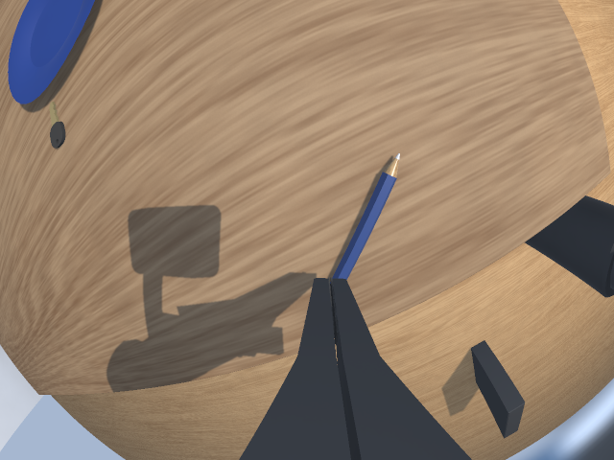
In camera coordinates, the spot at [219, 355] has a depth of 175 mm.
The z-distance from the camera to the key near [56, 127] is 121 mm.
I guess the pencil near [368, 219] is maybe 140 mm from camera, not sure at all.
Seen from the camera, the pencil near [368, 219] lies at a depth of 128 mm.
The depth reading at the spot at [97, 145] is 128 mm.
